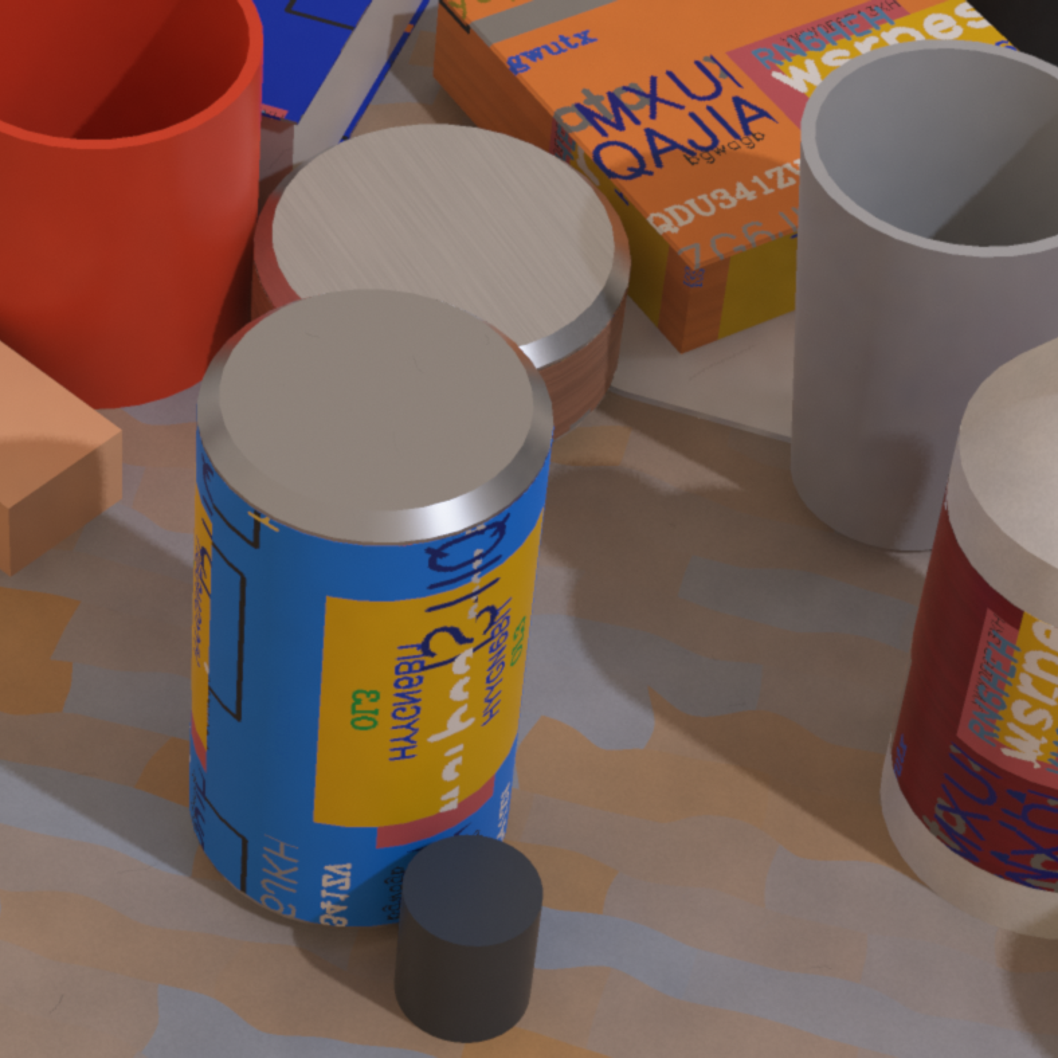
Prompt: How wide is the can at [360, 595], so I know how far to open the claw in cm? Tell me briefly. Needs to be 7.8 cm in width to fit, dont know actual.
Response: 6.4 cm or so.

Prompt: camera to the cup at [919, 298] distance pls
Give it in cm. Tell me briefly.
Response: Estimated at 78.7 cm.

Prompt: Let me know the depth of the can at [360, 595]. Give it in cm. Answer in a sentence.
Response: The can at [360, 595] sits about 70.3 cm away.

